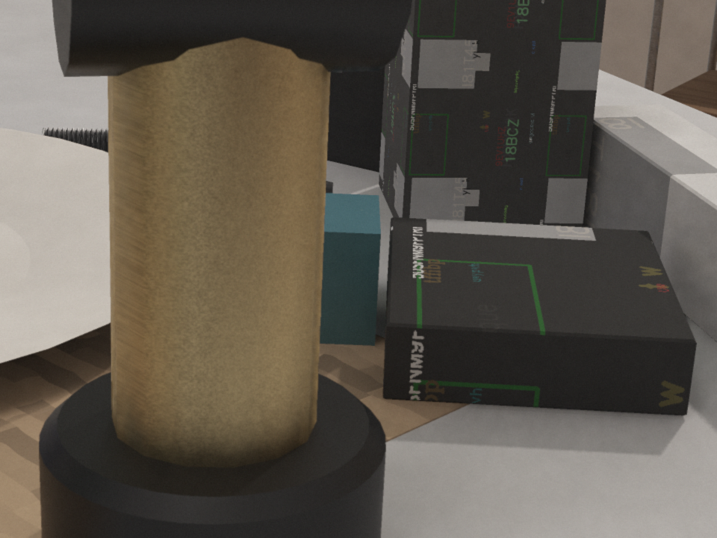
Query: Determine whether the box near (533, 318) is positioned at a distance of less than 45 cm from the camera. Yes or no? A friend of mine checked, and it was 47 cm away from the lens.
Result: no
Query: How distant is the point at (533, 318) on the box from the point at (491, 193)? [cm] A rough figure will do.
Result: 15 cm
